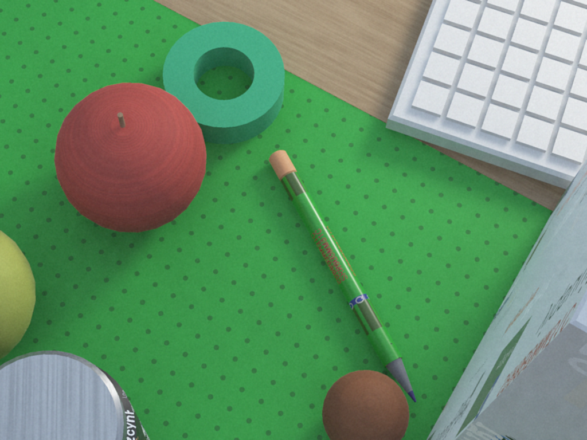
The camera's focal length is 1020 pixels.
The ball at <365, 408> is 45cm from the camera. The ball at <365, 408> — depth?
45cm

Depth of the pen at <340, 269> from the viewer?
51cm

